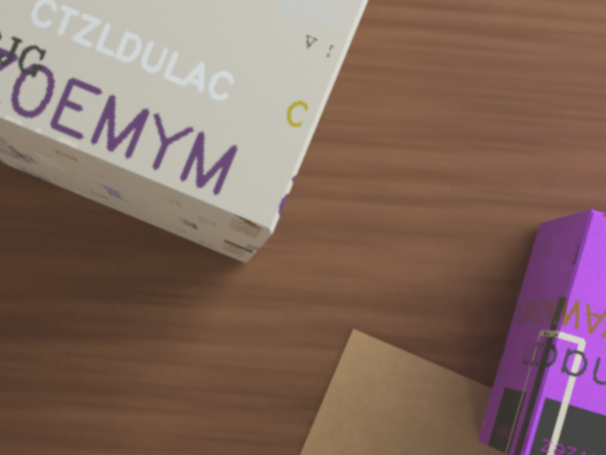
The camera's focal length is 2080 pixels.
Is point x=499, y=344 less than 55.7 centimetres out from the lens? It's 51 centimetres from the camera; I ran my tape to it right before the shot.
Yes
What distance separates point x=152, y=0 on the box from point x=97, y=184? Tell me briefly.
Straight line: 8.9 centimetres.
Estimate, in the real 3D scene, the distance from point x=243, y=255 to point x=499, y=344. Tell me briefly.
It comes to 8 centimetres.
